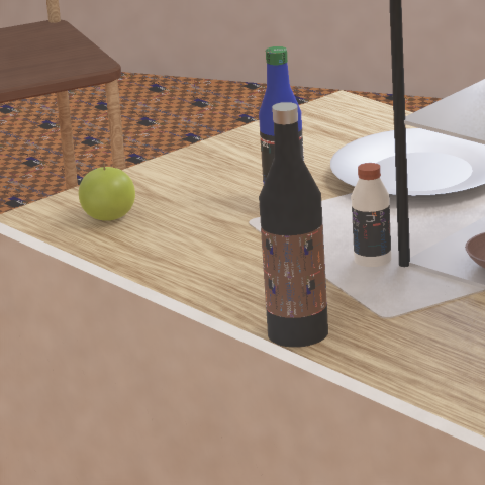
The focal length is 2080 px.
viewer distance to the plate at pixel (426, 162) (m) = 3.09
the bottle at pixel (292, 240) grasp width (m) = 0.07
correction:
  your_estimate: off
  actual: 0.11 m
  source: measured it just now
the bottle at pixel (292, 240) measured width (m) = 0.11
